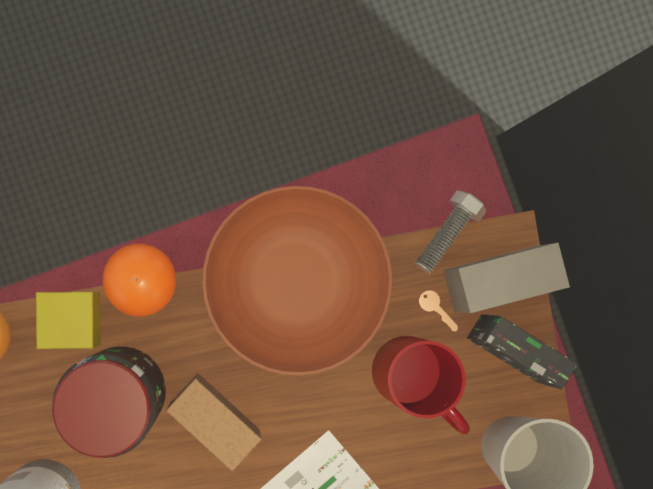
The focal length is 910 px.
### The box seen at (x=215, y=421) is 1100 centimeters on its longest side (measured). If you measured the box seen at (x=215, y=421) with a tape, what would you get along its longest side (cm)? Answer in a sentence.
1100 centimeters can't be right. It looks like about 8.5 centimeters.

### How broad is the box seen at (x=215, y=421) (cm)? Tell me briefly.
Close to 4.6 centimeters.

